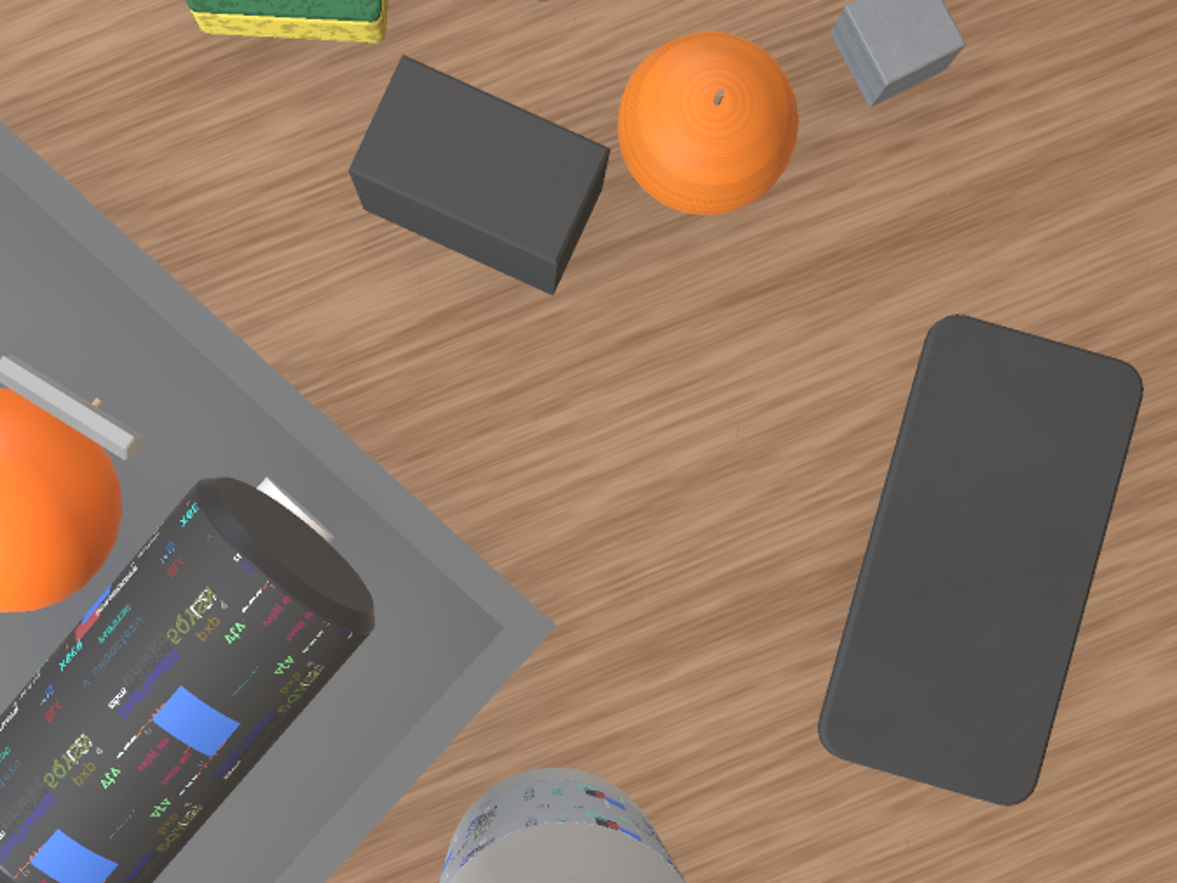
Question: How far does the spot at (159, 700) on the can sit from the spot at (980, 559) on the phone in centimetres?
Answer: 28.5 centimetres

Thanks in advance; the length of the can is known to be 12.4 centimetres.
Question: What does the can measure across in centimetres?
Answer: 6 centimetres

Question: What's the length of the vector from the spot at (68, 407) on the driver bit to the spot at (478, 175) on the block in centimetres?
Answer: 13.9 centimetres

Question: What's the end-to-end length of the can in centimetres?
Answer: 12.4 centimetres

